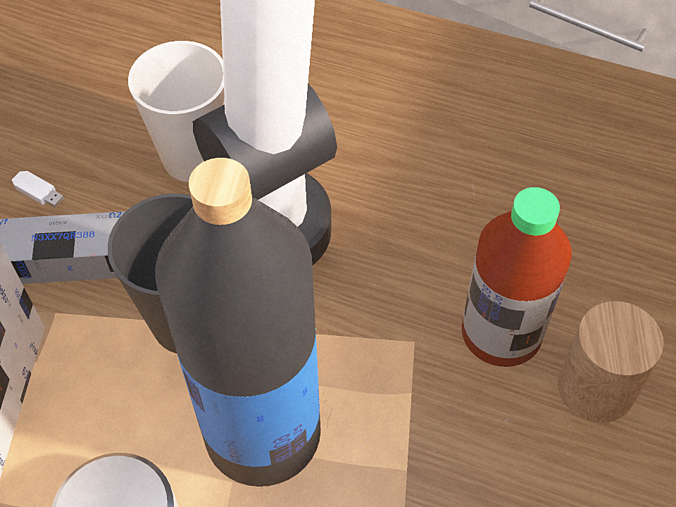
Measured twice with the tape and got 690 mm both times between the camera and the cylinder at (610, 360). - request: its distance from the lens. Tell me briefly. Seen from the camera, the cylinder at (610, 360) lies at a depth of 690 mm.
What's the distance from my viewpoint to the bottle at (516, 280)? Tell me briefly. The camera is separated from the bottle at (516, 280) by 678 mm.
